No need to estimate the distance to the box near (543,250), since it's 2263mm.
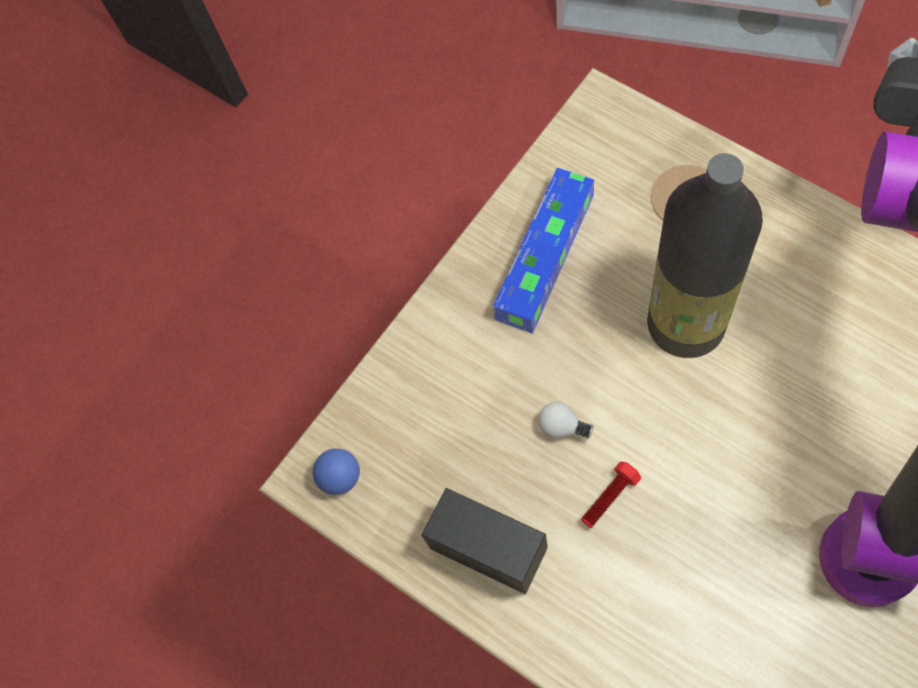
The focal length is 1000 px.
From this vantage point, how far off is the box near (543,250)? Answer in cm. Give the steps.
Distance from the camera ≈ 226.3 cm, as given
No estimate is needed, so the answer is 226.3 cm.
